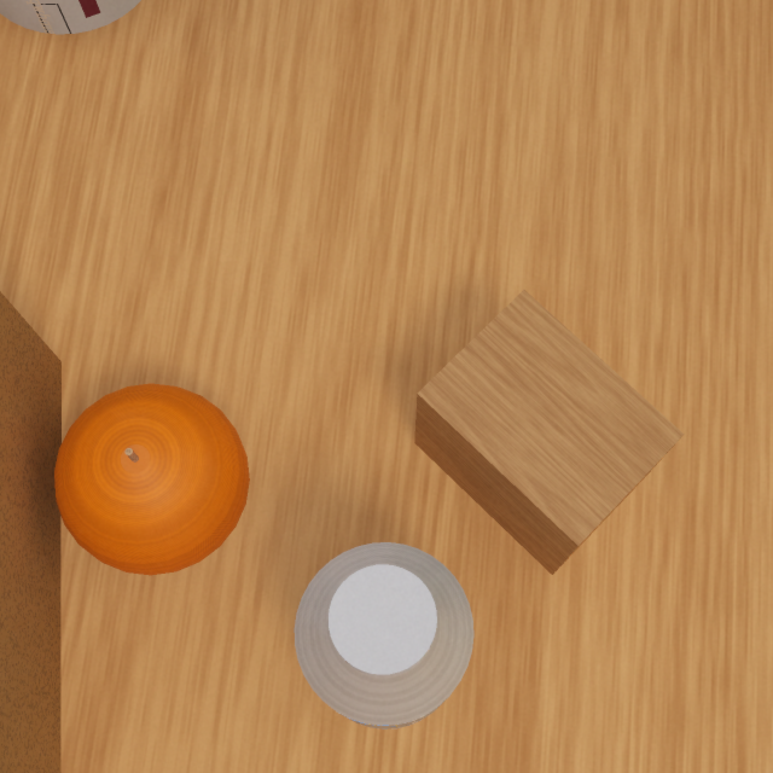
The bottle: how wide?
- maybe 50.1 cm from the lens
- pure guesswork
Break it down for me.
Depth ~ 36.9 cm
Endpoints: (320, 696), (447, 569)
Apparent span = sqrt((447 - 320)**2 + (696 - 569)**2) = 180 px
Focal length ~ 1220 px
Actual span = depth * apparent span / focal length = 36.9 * 180 / 1220 = 5.4 cm
